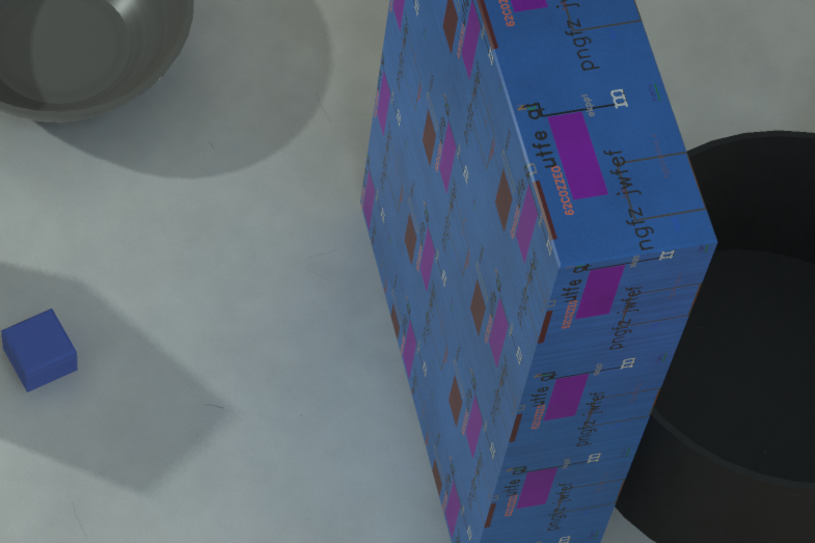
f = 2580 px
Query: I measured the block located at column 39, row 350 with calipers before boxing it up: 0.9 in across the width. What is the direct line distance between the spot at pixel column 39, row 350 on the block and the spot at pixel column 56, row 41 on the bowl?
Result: About 5.8 in
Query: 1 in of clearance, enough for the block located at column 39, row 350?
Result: Yes
